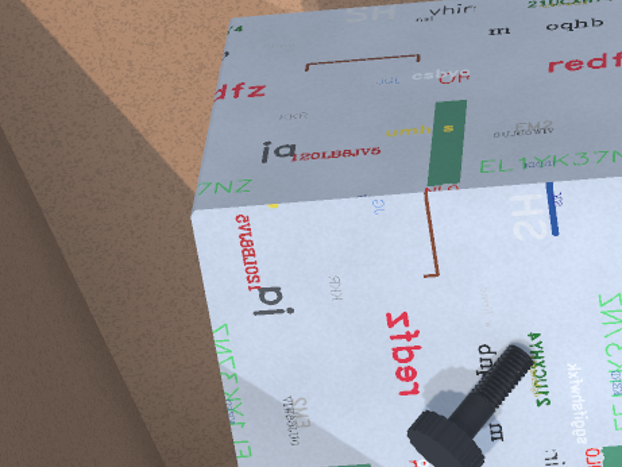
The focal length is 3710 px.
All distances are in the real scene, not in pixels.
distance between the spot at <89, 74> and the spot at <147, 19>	0.7 inches
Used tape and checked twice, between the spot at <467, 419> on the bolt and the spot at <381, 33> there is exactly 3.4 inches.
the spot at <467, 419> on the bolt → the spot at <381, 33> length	3.4 inches
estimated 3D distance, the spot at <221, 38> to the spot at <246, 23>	3.3 inches
